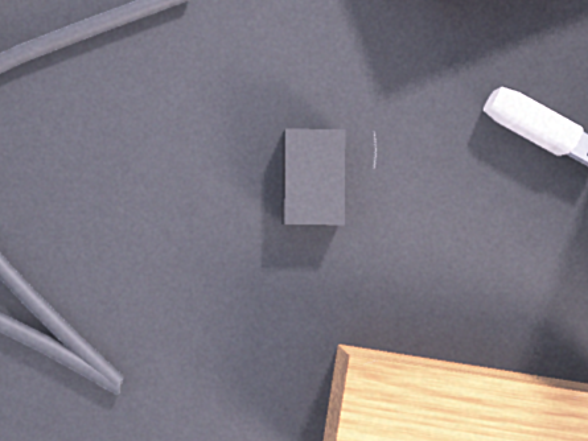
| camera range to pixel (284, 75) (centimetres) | 27 |
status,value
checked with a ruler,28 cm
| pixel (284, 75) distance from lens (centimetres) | 28 |
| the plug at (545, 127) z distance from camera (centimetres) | 28 |
